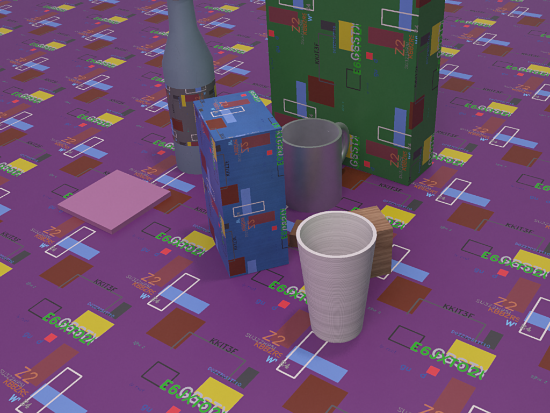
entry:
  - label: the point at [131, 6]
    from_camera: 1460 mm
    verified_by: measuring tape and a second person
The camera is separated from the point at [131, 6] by 1460 mm.
